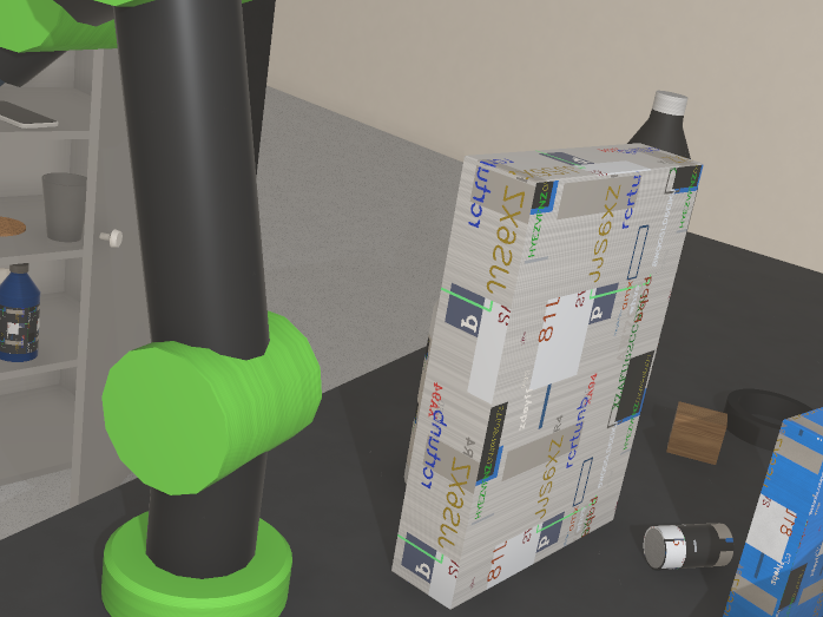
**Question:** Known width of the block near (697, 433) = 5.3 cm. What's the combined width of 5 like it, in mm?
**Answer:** 265 mm

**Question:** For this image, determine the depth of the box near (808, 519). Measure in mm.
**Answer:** about 822 mm

